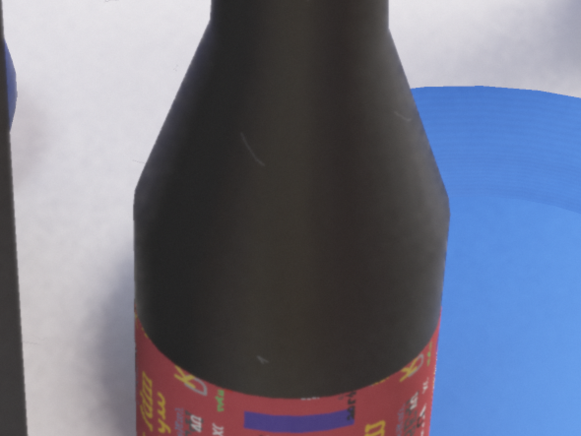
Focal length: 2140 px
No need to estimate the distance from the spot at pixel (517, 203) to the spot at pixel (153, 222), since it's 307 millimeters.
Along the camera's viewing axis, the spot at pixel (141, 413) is 511 millimeters out.
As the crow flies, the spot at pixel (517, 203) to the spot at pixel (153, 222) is 307 millimeters.
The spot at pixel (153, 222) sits 471 millimeters from the camera.
